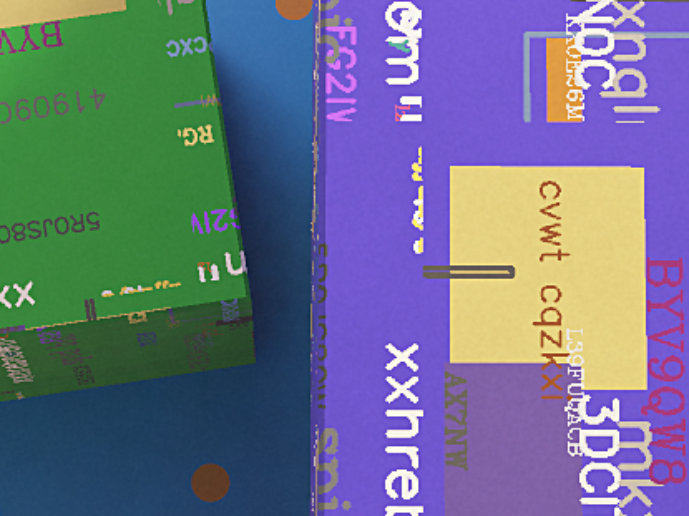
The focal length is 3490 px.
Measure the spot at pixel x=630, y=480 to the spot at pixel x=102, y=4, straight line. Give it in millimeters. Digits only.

262

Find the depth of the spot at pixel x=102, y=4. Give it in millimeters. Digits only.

660

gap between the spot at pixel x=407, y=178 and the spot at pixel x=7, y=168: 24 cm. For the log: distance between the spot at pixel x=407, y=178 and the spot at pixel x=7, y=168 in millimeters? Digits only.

240

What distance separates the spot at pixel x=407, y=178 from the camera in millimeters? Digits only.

437

